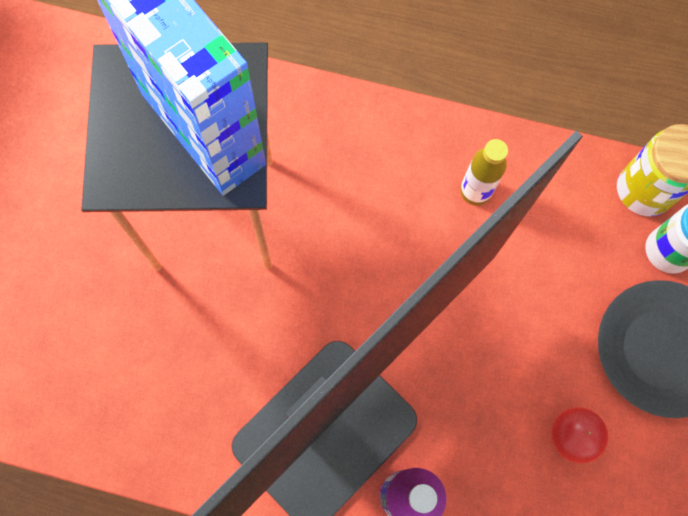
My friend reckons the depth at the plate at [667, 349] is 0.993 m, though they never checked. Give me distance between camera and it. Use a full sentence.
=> The plate at [667, 349] sits 1.149 m from the camera.
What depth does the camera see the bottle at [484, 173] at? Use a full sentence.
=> In camera coordinates, the bottle at [484, 173] has a depth of 1.098 m.
